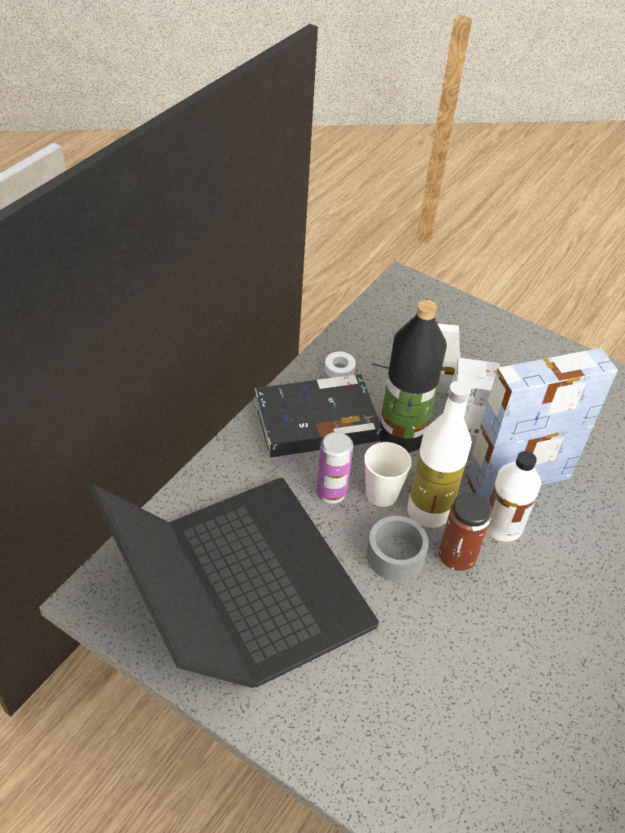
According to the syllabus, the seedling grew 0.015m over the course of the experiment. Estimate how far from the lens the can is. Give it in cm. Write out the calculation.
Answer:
Physical size: about 5.1 cm
Endpoints: (318, 465), (349, 469)
Size in pixels = sqrt((349 - 318)^2 + (469 - 465)^2) = 31 px
Focal length: about 890 px
Distance from the camera = focal length * physical size / size in pixels = 890 * 5.1 / 31 = 146.4 cm
